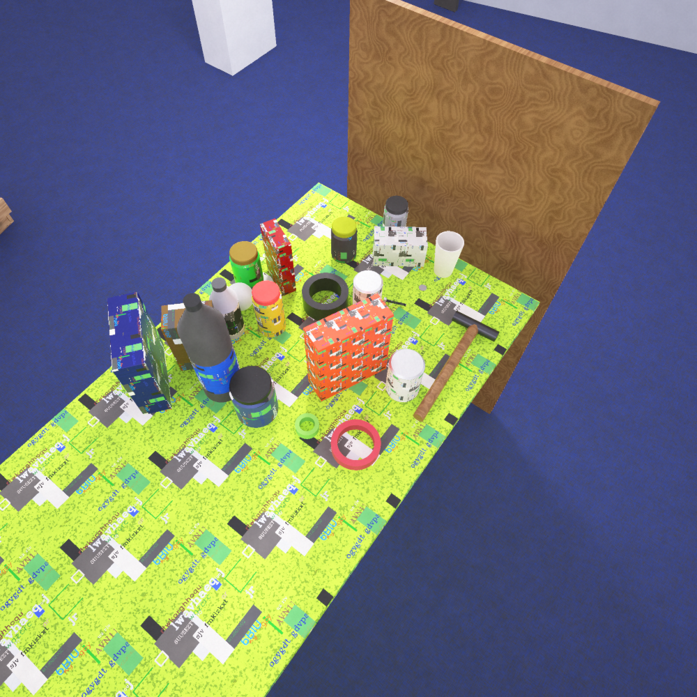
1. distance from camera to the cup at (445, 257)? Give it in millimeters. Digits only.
1314
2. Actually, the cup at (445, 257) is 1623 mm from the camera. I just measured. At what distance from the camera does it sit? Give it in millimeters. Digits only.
1623
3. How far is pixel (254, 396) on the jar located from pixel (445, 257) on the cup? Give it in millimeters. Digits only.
703
